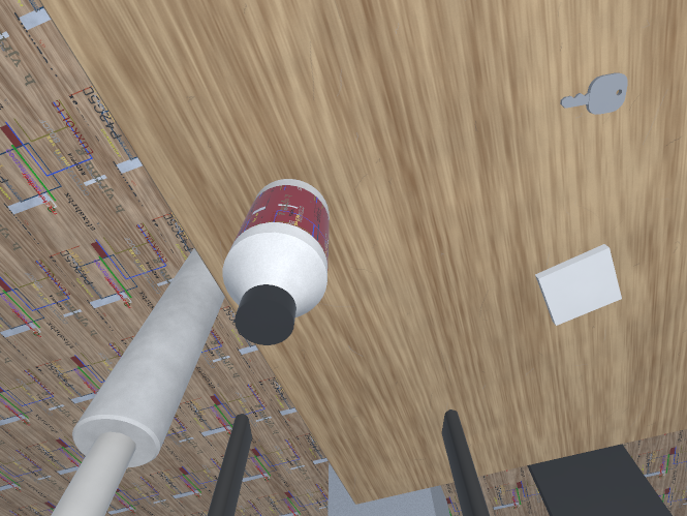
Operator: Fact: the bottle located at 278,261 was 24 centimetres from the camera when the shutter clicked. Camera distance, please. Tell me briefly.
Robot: Depth: 24 centimetres.
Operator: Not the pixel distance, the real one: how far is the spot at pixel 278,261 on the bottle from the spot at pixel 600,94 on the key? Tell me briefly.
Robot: I get 28.7 centimetres.
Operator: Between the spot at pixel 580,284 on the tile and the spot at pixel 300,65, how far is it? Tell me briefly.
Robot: 34 centimetres
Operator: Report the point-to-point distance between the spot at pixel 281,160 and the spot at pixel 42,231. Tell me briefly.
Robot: It comes to 156.1 centimetres.
